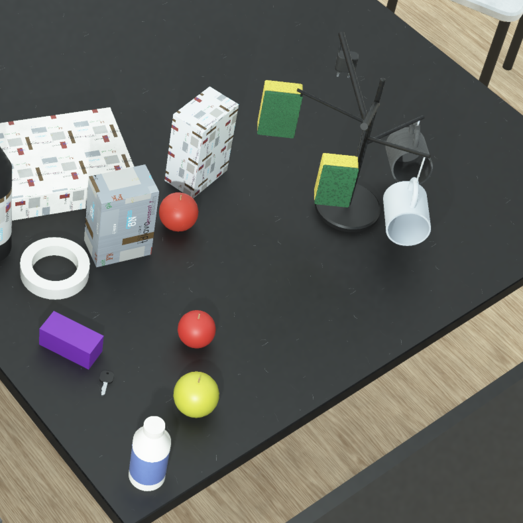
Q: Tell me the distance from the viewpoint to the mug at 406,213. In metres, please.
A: 2.22
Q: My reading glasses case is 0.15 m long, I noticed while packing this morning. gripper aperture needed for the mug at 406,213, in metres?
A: 0.07
